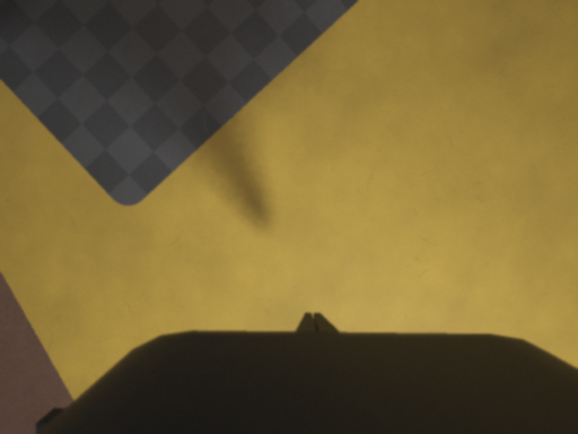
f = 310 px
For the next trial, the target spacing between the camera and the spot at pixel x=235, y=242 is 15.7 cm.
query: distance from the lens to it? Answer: I'd say 18.4 cm.
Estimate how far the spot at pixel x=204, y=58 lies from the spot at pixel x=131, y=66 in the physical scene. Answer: I get 4.2 cm.
